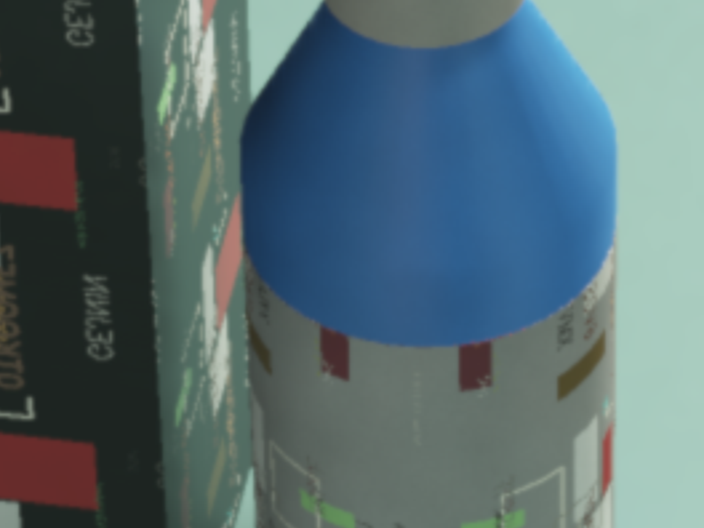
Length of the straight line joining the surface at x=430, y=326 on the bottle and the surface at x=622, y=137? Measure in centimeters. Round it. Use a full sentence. Measured in 3D, the distance from the surface at x=430, y=326 on the bottle to the surface at x=622, y=137 is 17 centimeters.
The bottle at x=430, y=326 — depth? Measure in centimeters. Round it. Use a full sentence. The bottle at x=430, y=326 sits 91 centimeters from the camera.
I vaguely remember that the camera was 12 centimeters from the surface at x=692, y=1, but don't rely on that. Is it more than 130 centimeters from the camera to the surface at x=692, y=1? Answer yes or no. no
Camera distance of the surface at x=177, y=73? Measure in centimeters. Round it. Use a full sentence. The camera depth at the surface at x=177, y=73 is 91 centimeters.
